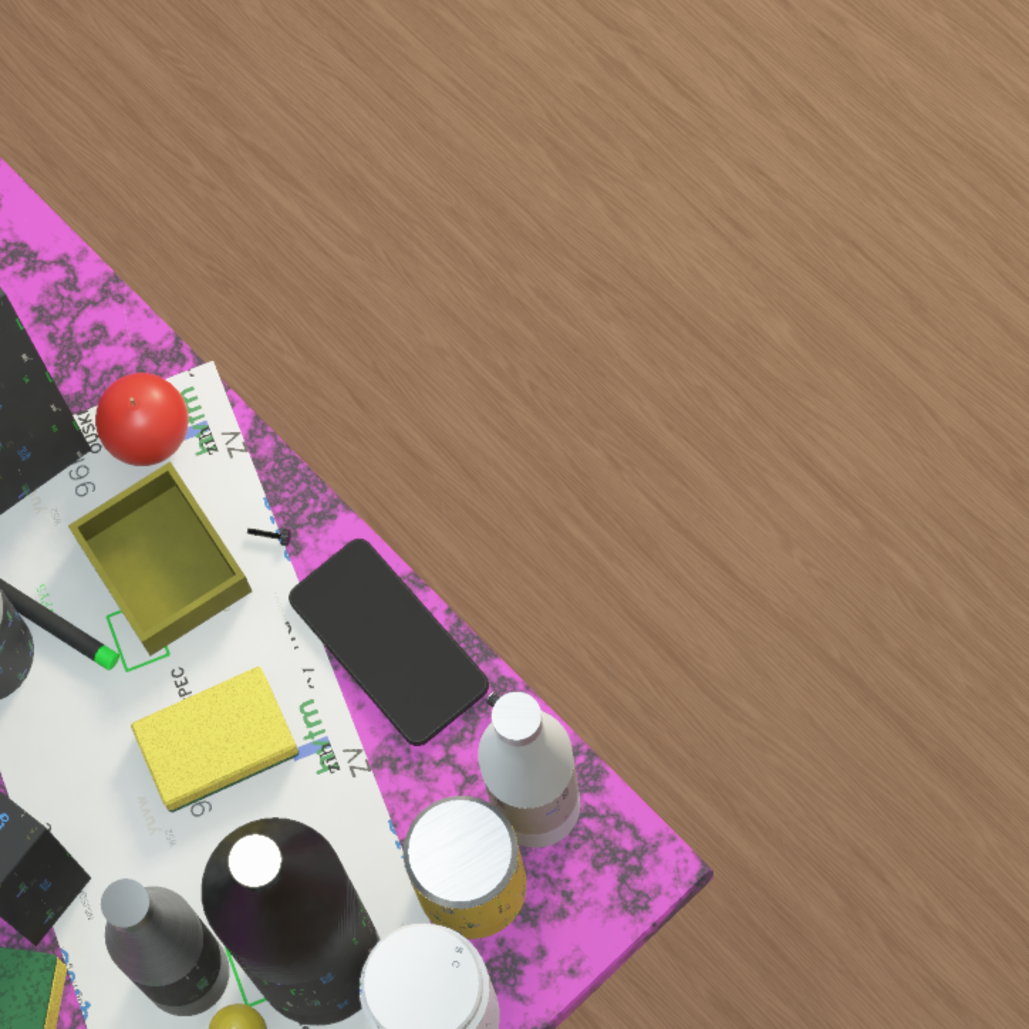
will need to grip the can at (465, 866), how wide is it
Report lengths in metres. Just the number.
0.07
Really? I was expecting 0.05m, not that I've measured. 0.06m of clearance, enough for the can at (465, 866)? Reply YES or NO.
NO
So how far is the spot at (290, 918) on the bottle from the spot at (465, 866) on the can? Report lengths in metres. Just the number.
0.19
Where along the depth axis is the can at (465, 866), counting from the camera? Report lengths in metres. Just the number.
1.93
